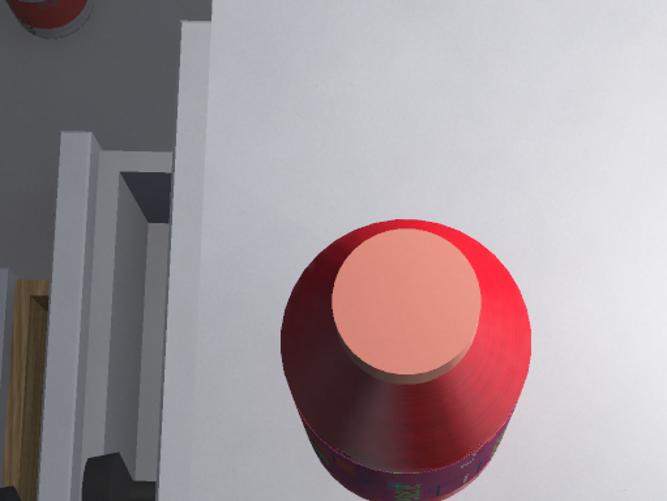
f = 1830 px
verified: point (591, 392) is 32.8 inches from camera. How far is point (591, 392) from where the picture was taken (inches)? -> 32.8 inches.
